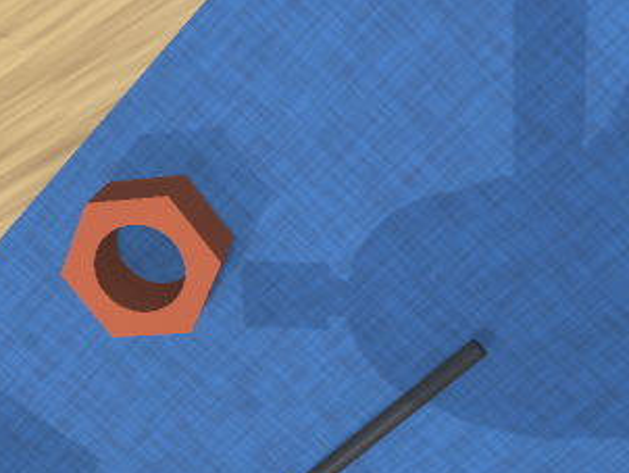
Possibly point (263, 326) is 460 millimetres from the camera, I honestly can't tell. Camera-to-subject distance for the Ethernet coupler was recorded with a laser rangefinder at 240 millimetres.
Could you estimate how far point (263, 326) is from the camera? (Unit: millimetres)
Close to 256 millimetres.
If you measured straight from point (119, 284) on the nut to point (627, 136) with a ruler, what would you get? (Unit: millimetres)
It comes to 139 millimetres.
